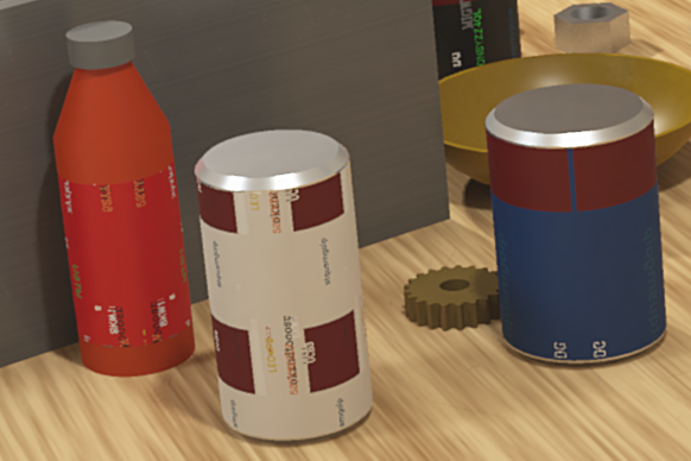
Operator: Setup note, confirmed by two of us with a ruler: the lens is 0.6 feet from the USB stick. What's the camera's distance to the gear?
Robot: 4.3 feet
